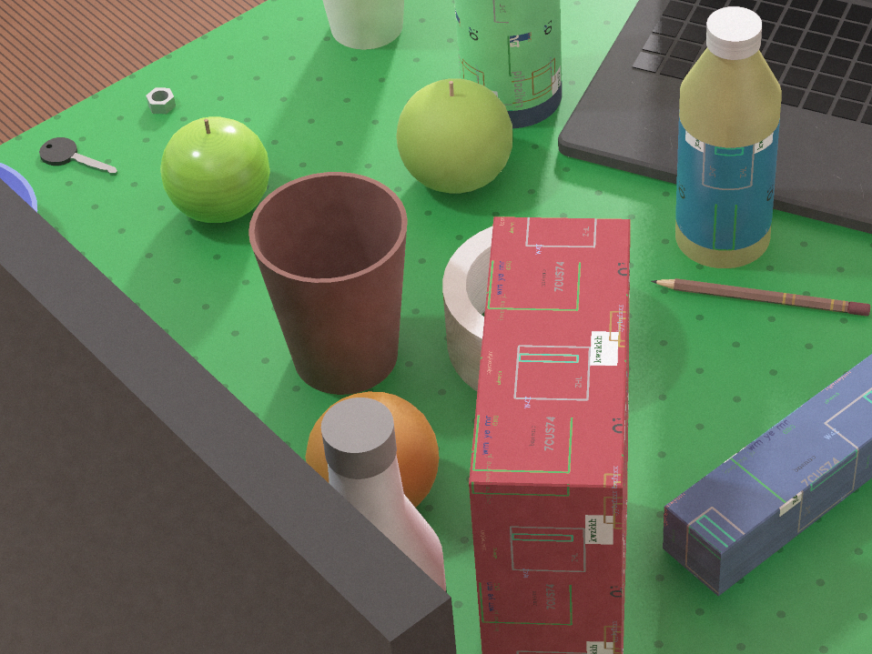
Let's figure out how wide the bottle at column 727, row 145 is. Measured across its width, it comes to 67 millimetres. 67 millimetres.
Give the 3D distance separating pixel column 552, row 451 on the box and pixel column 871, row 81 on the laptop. About 654 millimetres.
